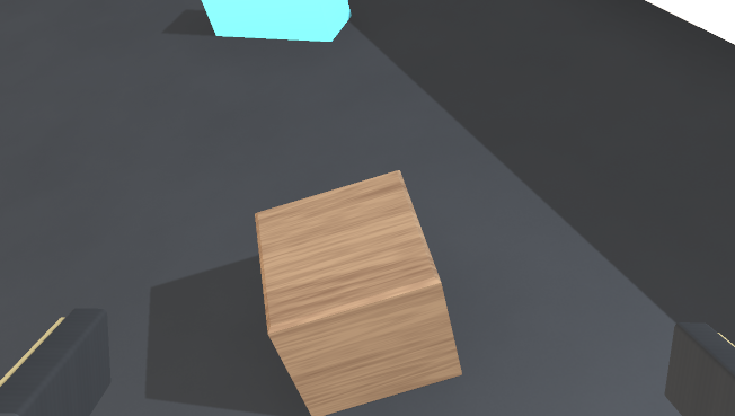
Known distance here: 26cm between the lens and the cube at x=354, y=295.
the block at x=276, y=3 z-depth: 52cm
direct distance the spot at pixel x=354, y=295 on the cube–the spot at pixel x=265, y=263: 4cm
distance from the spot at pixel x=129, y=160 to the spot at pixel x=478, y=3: 27cm
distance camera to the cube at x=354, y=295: 26cm
